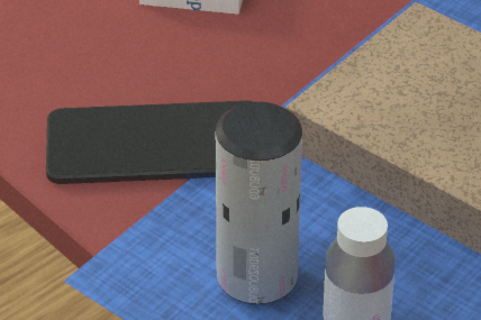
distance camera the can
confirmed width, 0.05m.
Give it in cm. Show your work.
Physical span = 5.0 cm (your figure)
Edge pixels: (216, 202), (299, 202)
Span in the image = 299 - 216 = 83 px
Focal length ≈ 1760 px
Depth = focal length · physical span / span in the image = 1760 · 5.0 / 83 = 106.0 cm
